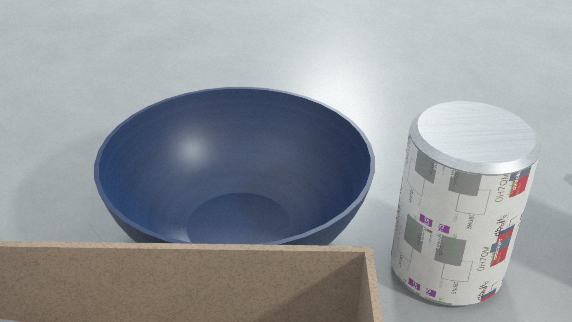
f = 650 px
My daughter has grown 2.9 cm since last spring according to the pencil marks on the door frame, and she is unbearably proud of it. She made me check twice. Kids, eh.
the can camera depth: 35.6 cm.
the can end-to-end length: 12.6 cm.
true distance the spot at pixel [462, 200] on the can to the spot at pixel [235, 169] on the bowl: 20 cm.
